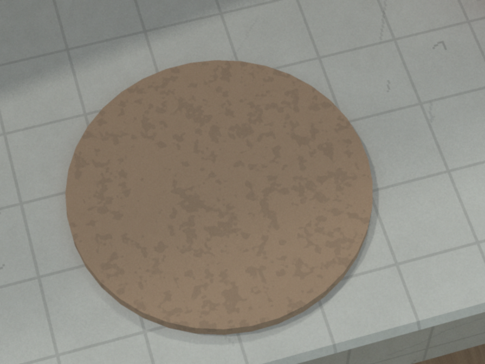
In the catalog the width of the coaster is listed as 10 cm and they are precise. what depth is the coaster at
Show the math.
Real size ≈ 10.0 cm (as stated)
Opposite edges: (65, 192), (371, 201)
Size in pixels = √((371 - 65)² + (201 - 192)²) = 306 px
Focal length ≈ 1360 px
Depth = focal length · real size / size in pixels = 1360 · 10.0 / 306 = 44.4 cm
